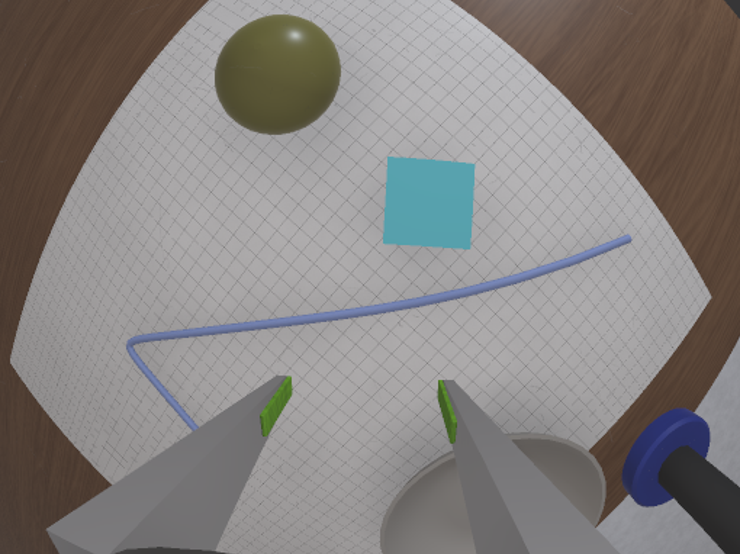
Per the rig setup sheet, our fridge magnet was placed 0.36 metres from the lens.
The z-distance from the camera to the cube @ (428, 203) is 0.17 metres.
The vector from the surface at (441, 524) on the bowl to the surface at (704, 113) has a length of 0.38 metres.
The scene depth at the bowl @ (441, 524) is 0.23 metres.
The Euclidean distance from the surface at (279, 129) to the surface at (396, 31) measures 0.1 metres.
